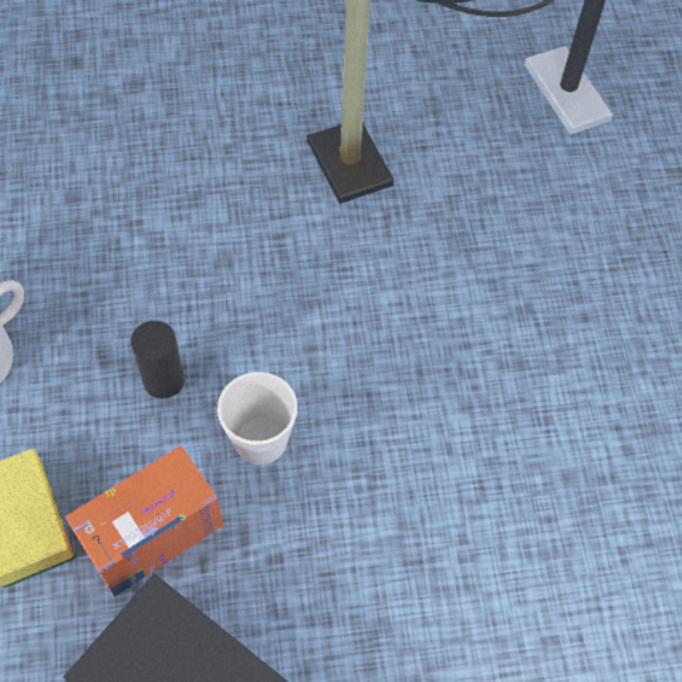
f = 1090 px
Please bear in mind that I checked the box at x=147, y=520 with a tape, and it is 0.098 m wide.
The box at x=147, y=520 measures 0.098 m across.
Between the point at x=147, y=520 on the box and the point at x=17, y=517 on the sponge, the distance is 0.112 m.
